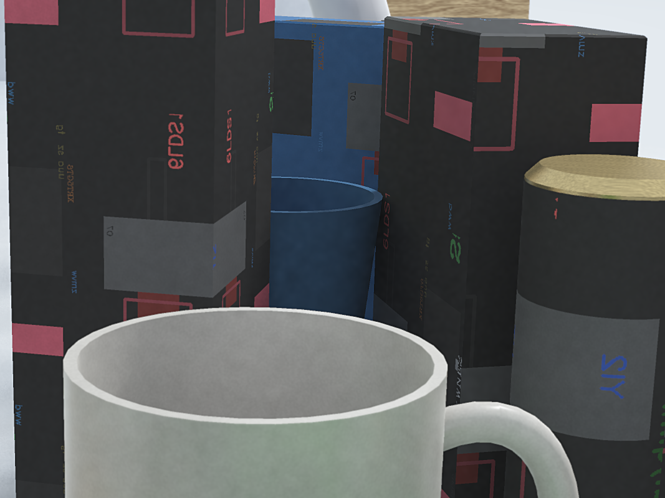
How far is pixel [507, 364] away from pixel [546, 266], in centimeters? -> 6.9cm
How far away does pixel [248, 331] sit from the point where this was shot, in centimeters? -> 34.9cm
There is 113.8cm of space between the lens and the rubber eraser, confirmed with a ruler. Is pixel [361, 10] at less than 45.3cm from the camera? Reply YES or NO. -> NO
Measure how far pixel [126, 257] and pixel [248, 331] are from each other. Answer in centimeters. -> 5.8cm
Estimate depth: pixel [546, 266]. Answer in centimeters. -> 37cm
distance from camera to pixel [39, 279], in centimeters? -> 39.4cm
